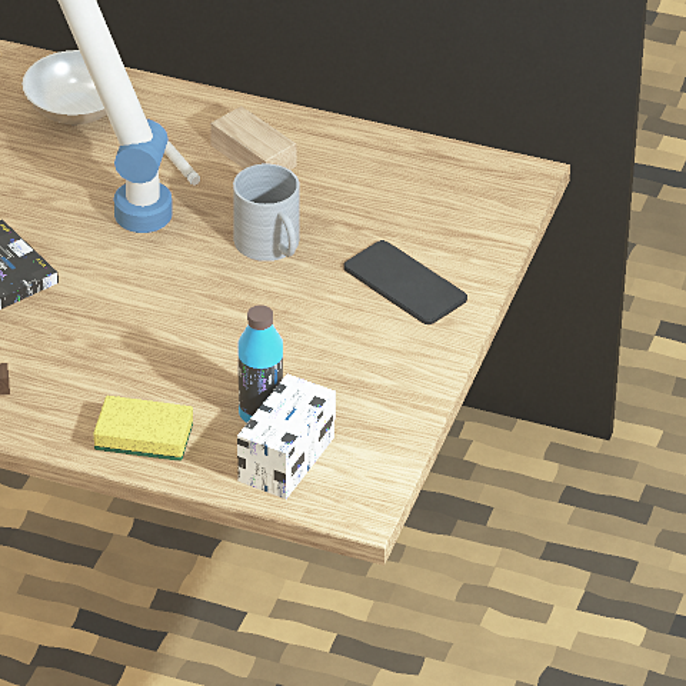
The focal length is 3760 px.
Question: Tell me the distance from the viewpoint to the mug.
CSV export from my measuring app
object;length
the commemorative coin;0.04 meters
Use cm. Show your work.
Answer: Real span ≈ 12.1 cm
Edge pixels: (265, 165), (265, 260)
Apparent span = 260 - 165 = 95 px
Depth = focal length × real span / apparent span = 3760 × 12.1 / 95 = 478.9 cm
